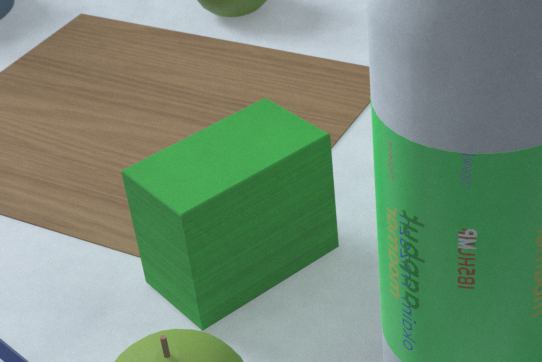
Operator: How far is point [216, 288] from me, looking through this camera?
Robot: 48.7 cm.
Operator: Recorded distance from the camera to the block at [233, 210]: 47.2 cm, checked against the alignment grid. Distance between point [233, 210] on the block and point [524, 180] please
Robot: 16.6 cm.
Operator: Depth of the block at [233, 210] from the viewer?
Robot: 47.2 cm.
